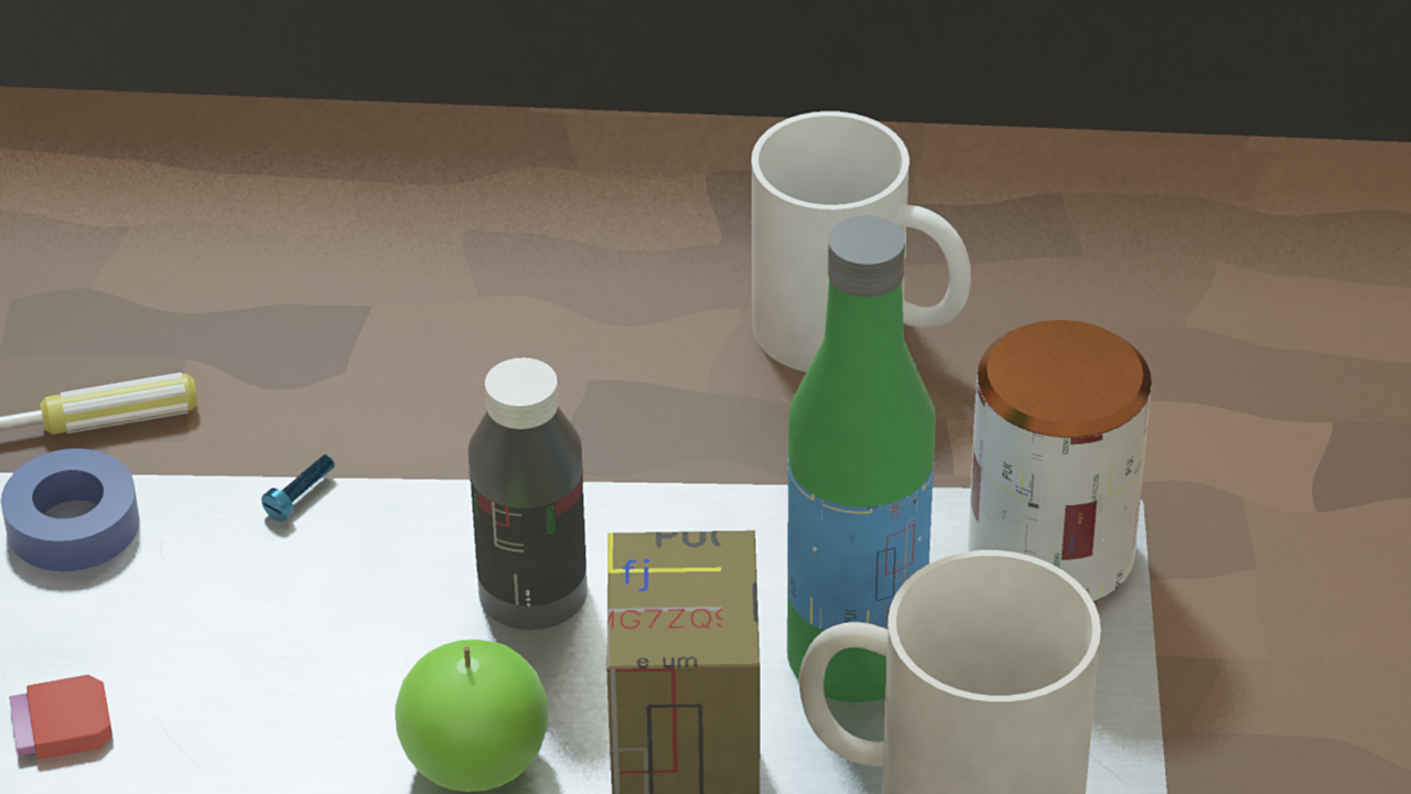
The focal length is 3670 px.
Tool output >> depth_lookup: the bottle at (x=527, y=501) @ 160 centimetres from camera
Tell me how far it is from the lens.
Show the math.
Depth ≈ 160.0 cm (your figure)
There's nothing to calculate: the depth is 160.0 cm.
